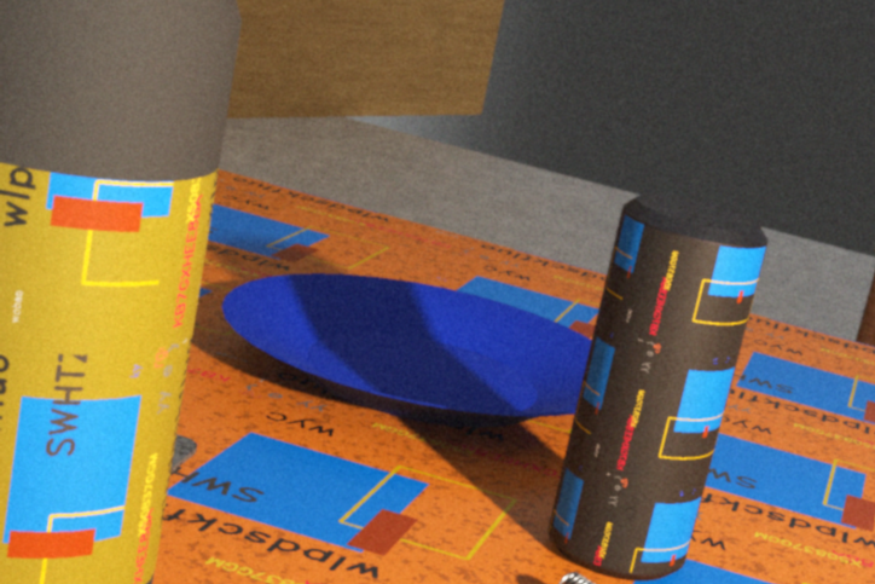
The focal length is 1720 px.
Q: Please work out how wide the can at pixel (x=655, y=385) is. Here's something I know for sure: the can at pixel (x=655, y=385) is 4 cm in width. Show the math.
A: Actual size = 4.0 cm (given)
No estimate is needed, so the answer is 4.0 cm.
